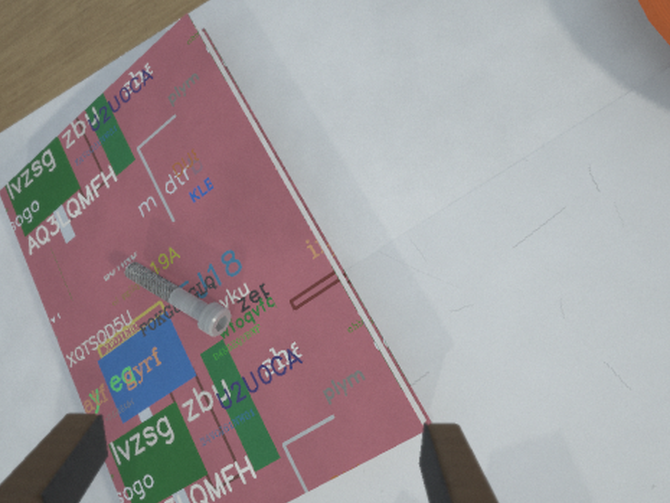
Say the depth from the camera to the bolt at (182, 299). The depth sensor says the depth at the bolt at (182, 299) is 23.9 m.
Roughly 23.9 cm. The 23.9 m figure must have the wrong number or unit.
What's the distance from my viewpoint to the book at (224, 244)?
24.8 cm.
